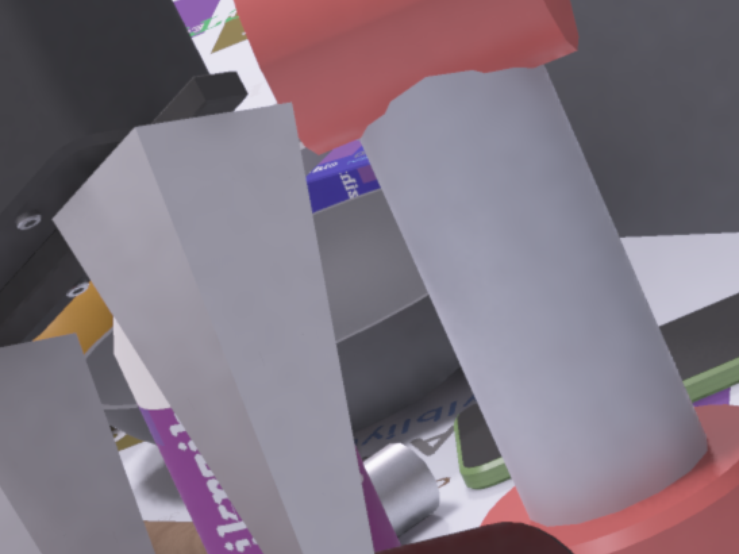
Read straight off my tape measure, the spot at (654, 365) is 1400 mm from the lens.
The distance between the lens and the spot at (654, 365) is 1400 mm.
